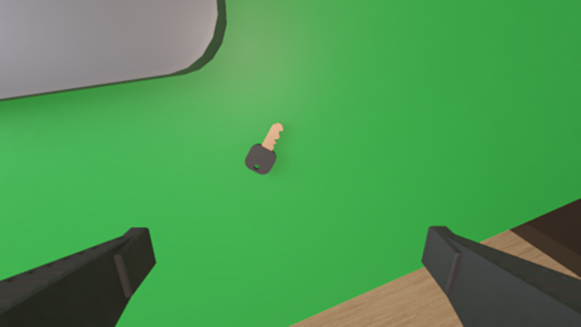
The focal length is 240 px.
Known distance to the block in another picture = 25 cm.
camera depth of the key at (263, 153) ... 17 cm
